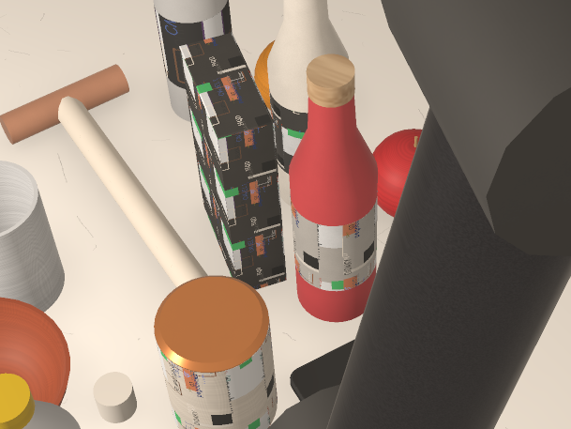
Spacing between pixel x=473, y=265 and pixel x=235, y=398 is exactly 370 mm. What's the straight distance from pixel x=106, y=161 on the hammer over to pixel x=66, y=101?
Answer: 82 mm
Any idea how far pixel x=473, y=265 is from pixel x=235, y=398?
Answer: 370 mm
